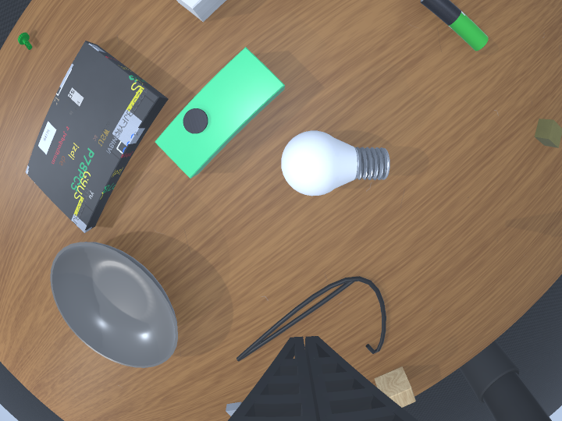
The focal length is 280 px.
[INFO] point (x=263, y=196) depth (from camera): 24.2 centimeters
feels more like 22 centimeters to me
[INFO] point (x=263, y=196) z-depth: 24.2 centimeters
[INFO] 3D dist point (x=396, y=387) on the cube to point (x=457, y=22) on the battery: 39.9 centimeters
